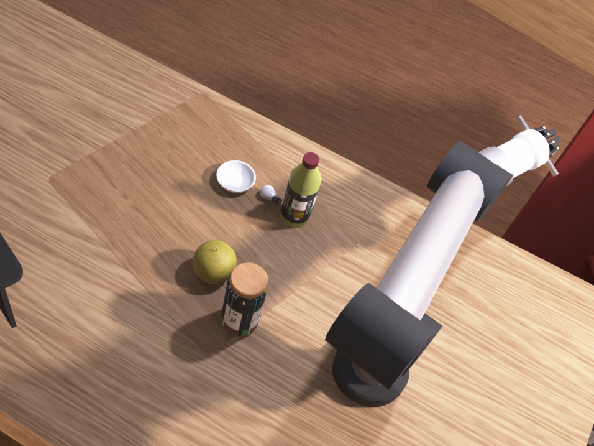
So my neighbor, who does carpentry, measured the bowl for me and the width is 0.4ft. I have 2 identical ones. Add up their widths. 0.8ft
